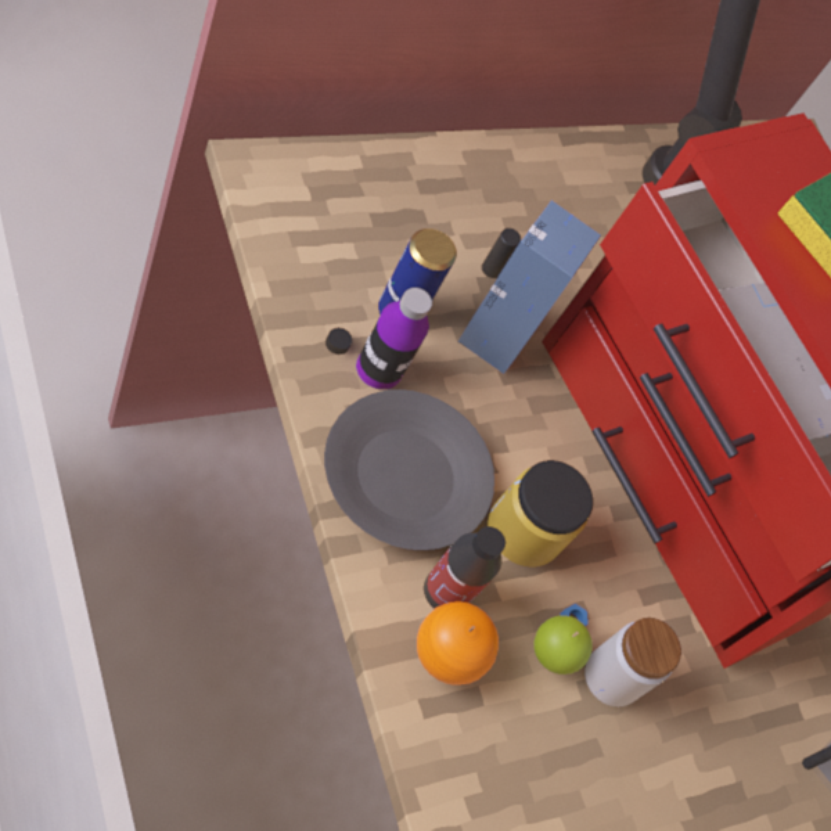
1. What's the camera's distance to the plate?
approximately 147 cm
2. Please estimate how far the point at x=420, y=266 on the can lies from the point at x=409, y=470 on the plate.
approximately 22 cm
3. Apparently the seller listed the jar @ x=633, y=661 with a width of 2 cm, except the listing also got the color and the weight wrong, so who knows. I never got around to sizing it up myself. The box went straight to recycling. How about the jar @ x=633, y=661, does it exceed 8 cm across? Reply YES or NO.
NO
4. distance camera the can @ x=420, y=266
approximately 145 cm
